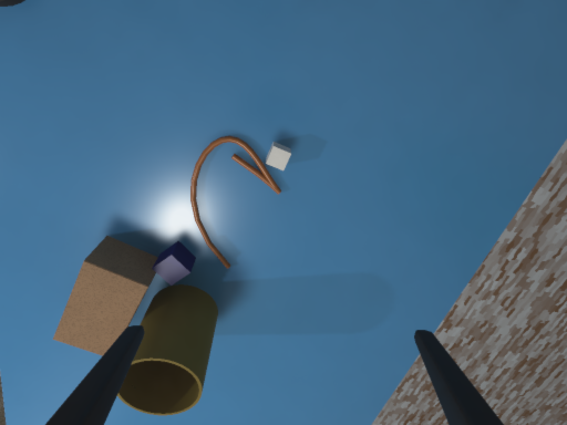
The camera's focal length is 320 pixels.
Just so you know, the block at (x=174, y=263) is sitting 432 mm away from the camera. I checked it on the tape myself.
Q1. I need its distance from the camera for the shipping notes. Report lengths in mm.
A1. 432 mm

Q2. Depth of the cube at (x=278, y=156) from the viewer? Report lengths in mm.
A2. 385 mm

